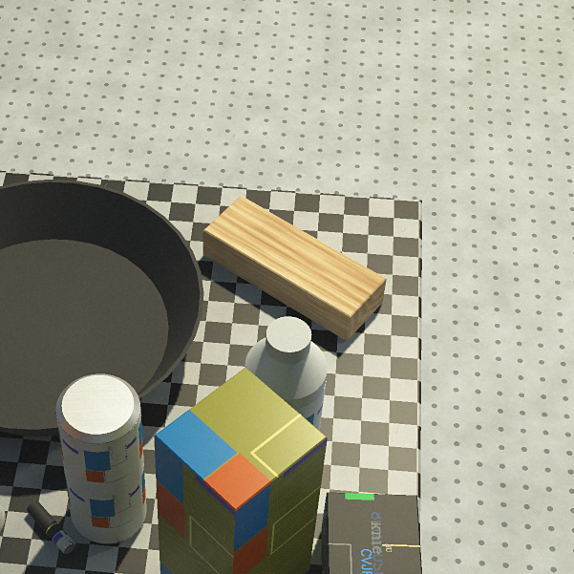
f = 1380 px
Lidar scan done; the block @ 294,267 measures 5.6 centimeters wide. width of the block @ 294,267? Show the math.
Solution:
Actual size = 5.6 cm (as stated)
No estimate is needed, so the answer is 5.6 cm.
